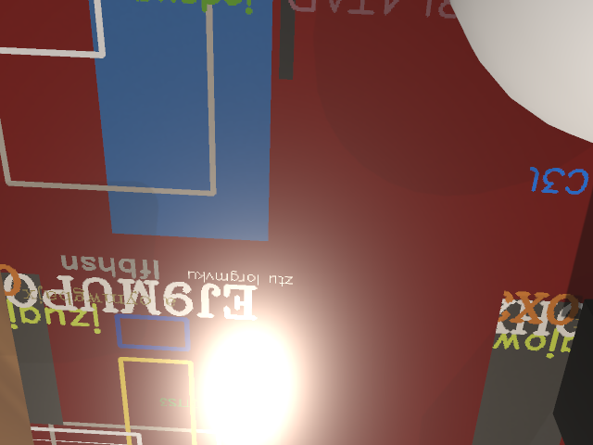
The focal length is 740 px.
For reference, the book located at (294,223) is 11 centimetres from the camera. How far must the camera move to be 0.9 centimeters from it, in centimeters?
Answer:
10.1 centimeters
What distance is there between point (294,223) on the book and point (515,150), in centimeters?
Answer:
Approx. 3.3 centimeters
